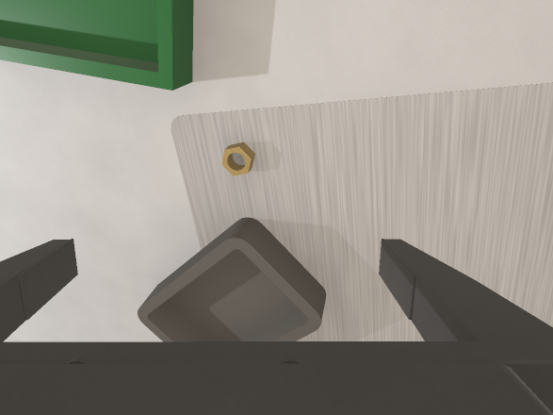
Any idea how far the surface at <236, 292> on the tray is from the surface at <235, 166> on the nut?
9.5 cm.

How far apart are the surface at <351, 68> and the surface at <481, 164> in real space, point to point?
8.1 cm.

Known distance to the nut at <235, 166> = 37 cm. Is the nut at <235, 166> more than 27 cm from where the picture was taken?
Yes.

